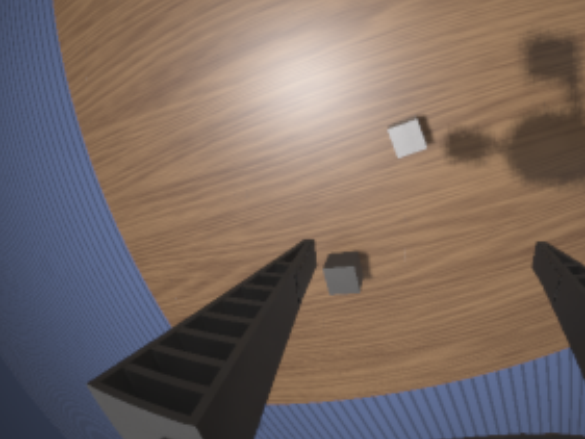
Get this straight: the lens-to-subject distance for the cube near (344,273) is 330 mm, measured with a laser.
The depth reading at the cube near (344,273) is 330 mm.
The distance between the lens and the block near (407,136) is 270 mm.
